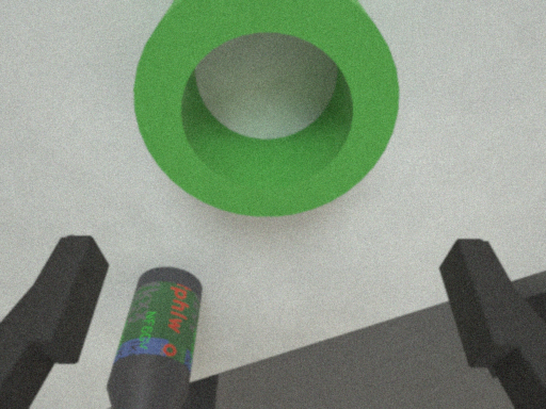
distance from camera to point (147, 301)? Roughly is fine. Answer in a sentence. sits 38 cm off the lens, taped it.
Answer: That's 38 cm.
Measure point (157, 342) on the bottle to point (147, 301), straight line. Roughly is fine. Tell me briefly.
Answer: 5 cm
